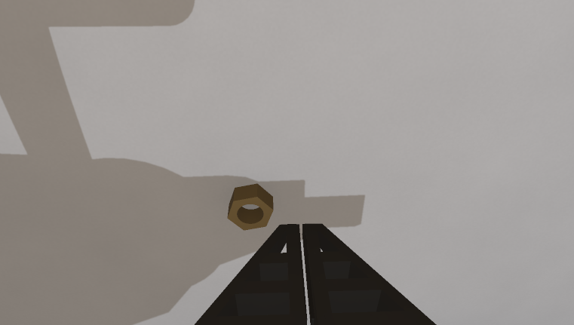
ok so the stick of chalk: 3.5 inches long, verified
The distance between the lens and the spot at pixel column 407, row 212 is 4.9 inches.
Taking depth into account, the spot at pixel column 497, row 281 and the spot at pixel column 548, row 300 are 1.3 inches apart.
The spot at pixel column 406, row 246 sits 5.3 inches from the camera.
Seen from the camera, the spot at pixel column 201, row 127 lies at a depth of 3.9 inches.
